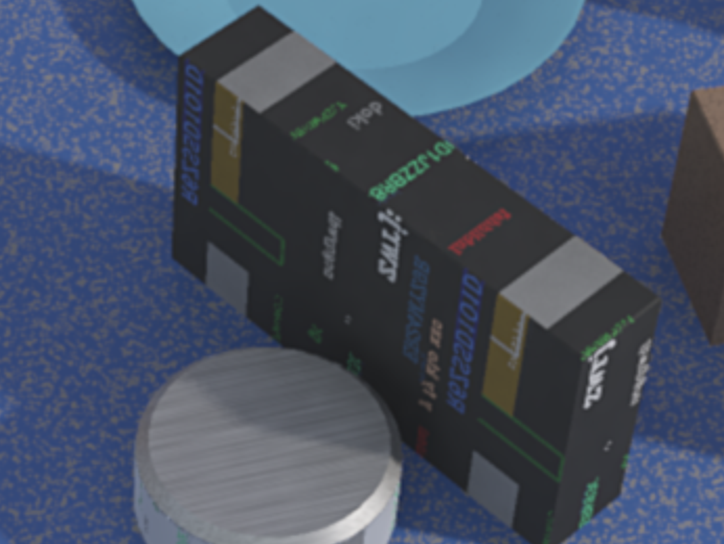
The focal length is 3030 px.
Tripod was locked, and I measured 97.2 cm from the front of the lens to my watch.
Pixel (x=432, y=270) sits 94.1 cm from the camera.
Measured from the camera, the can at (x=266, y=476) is 95 cm away.
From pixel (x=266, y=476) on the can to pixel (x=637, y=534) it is 12.8 cm.
